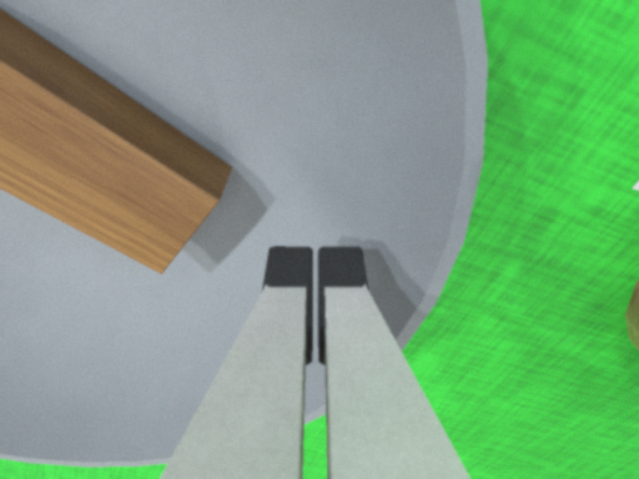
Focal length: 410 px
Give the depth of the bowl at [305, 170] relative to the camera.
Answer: Approx. 0.11 m
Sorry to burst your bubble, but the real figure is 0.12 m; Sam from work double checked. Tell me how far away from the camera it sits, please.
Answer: 0.12 m
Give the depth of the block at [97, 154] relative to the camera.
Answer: Approx. 0.1 m
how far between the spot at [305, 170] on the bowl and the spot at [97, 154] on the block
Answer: Approx. 0.05 m
